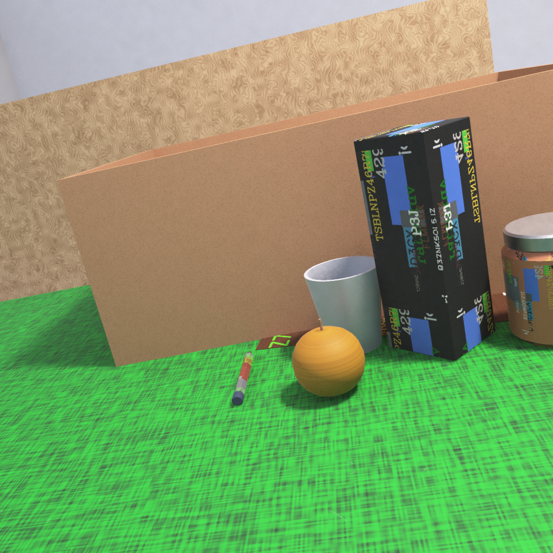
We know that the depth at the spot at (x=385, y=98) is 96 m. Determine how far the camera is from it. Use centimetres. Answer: 96 m can't be right. It looks like about 95.6 centimetres.
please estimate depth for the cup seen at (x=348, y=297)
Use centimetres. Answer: 54.3 centimetres.
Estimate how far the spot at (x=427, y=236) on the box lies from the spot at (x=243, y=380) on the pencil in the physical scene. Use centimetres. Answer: 21.4 centimetres.
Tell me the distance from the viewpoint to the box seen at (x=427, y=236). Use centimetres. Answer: 49 centimetres.
